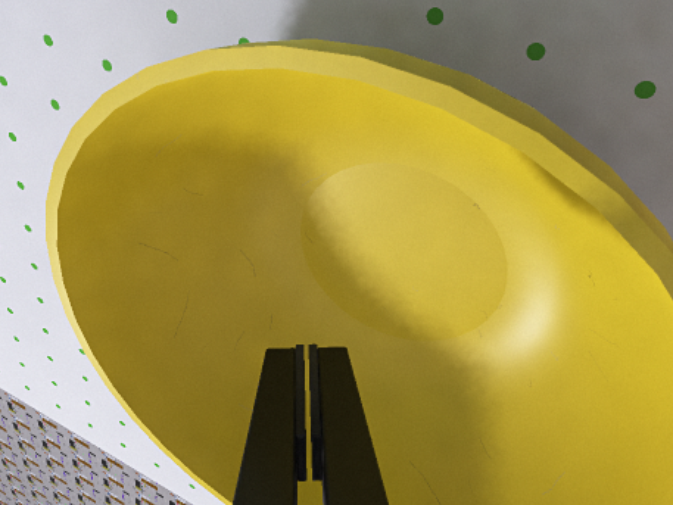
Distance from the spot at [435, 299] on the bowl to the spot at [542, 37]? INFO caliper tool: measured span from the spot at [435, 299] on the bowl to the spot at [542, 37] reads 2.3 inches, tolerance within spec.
2.3 inches
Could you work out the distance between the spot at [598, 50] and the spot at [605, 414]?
Approx. 2.5 inches
